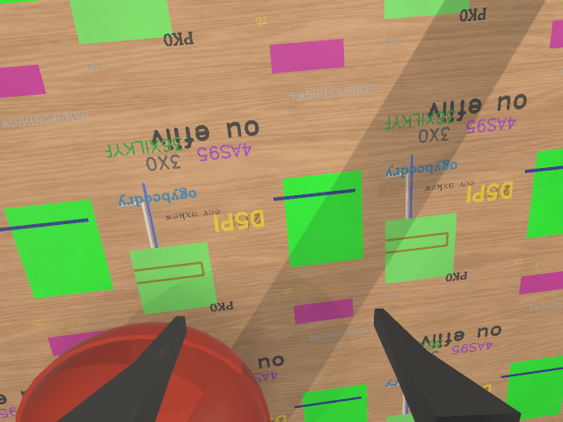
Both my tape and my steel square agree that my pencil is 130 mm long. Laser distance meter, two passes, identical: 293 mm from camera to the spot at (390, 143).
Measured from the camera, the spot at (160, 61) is 260 mm away.
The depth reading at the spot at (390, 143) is 293 mm.
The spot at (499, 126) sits 297 mm from the camera.
